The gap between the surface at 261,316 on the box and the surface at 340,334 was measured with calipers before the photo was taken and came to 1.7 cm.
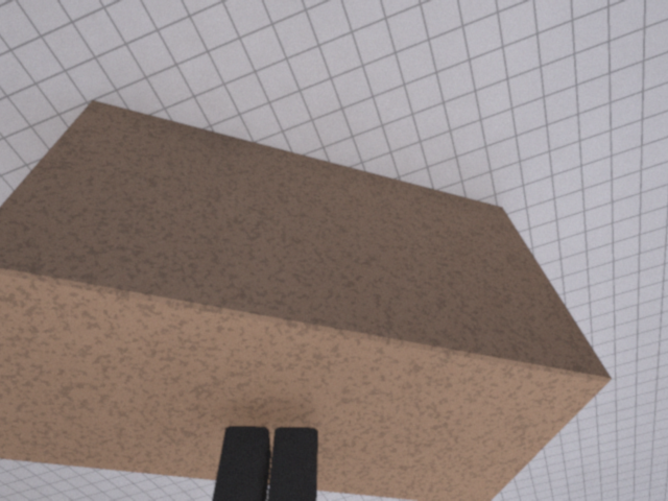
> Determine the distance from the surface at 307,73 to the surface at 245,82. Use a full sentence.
The surface at 307,73 and the surface at 245,82 are 1.9 cm apart.
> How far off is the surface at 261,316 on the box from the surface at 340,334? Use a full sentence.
Going straight from the surface at 261,316 on the box to the surface at 340,334 covers 1.7 cm.
